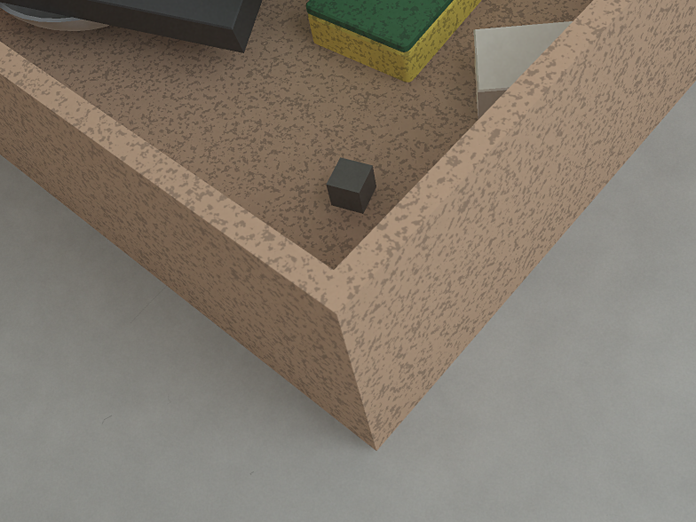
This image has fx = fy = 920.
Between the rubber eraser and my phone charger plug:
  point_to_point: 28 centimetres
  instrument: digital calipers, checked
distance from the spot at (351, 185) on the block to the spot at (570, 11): 17.1 centimetres
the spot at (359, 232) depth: 45.3 centimetres
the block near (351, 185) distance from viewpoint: 44.7 centimetres
